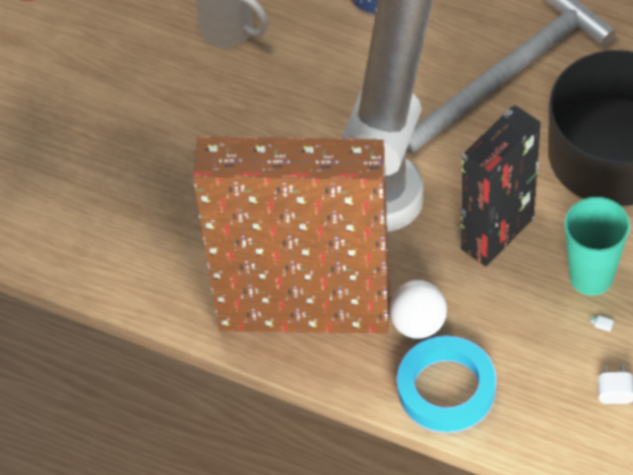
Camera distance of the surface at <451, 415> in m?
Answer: The surface at <451, 415> sits about 2.43 m away.
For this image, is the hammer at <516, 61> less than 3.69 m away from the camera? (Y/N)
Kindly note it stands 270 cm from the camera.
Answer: Y
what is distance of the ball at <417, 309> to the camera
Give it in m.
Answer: That's 2.46 m.
